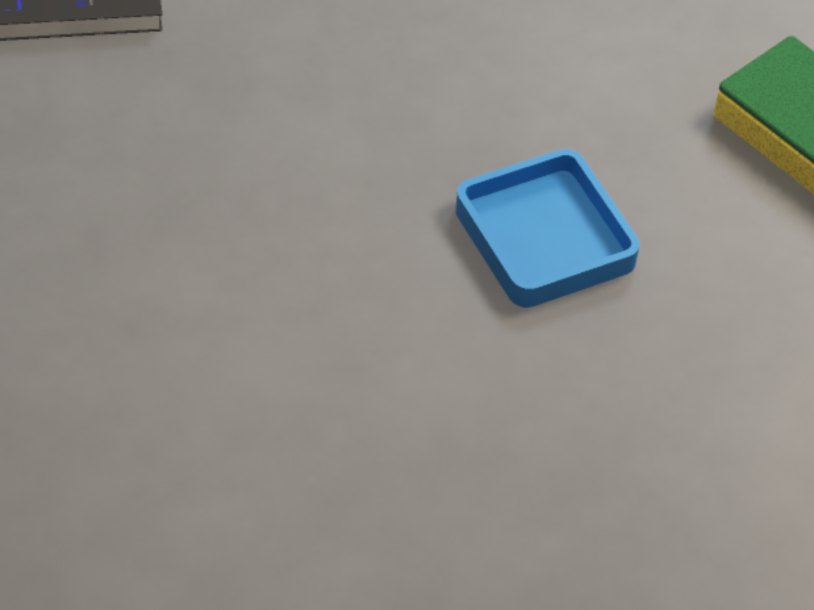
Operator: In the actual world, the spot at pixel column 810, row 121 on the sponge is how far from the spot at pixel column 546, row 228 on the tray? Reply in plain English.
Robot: Straight-line distance, the spot at pixel column 810, row 121 on the sponge to the spot at pixel column 546, row 228 on the tray: 0.18 m.
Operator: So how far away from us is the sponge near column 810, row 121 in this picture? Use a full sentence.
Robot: Relative to the camera, the sponge near column 810, row 121 sits at a depth of 1.77 m.
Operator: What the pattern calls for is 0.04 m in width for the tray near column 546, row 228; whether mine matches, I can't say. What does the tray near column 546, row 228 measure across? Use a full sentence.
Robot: In reality, the tray near column 546, row 228 is 0.09 m wide.
